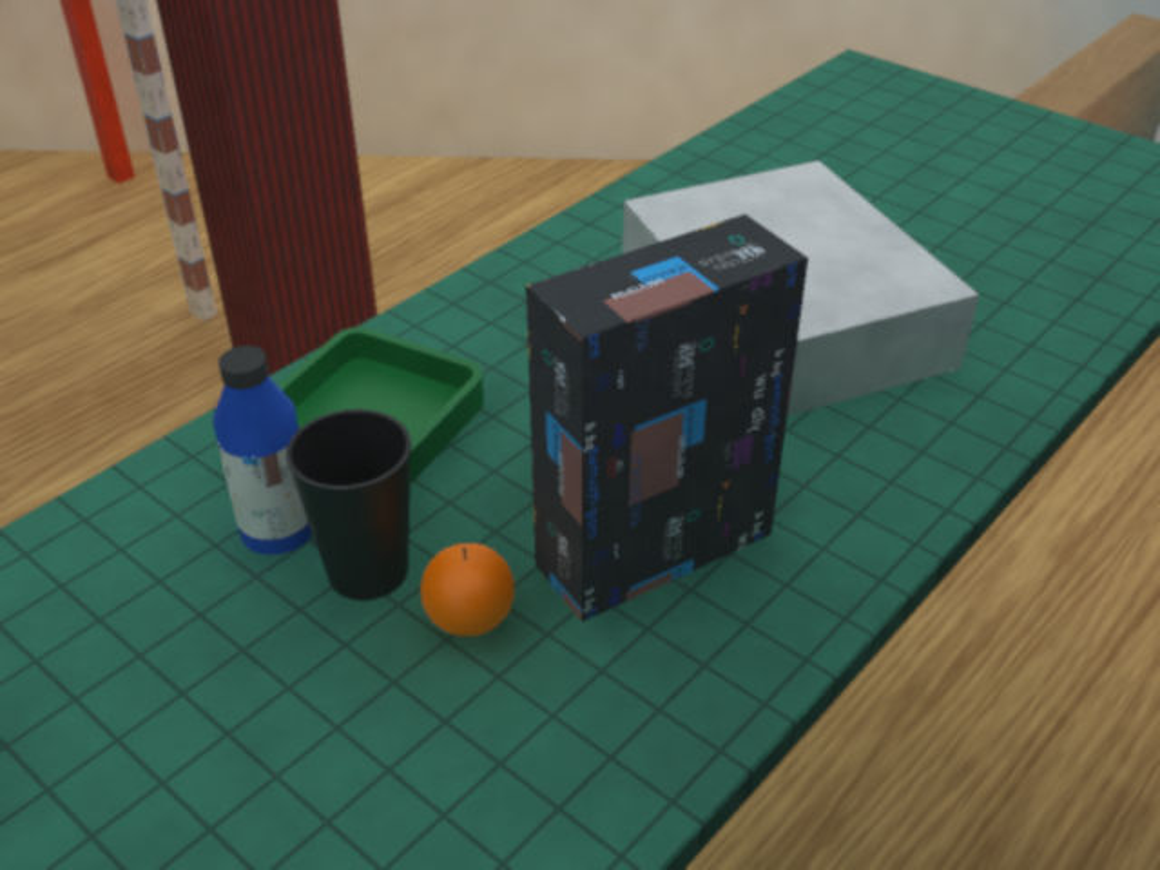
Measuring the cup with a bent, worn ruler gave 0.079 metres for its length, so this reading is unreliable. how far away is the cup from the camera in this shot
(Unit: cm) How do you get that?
Real size ≈ 12.6 cm
Edges: (348, 410), (348, 597)
Size in the image = 597 − 410 = 187 px
Focal length ≈ 1240 px
Distance = focal length × real size ÷ size in the image = 1240 × 12.6 ÷ 187 = 83.6 cm
